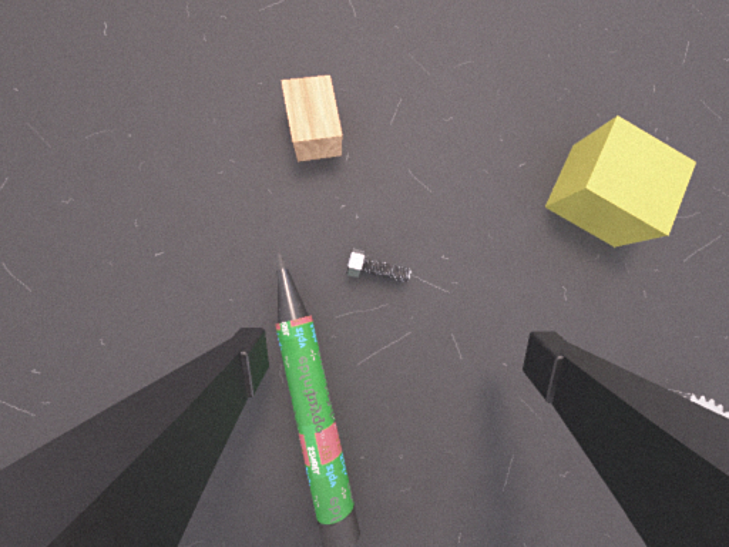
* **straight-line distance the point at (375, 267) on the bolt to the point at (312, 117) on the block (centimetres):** 8
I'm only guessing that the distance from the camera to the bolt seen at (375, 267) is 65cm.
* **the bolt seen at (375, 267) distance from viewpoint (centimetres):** 14.9
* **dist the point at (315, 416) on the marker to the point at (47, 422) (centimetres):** 12.4
